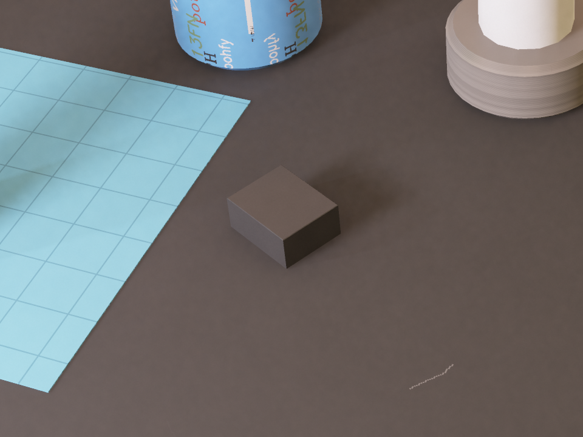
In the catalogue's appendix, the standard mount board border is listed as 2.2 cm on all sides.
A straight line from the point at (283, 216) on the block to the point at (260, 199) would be 1.7 cm long.
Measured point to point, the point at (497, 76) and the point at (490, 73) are 0.4 cm apart.
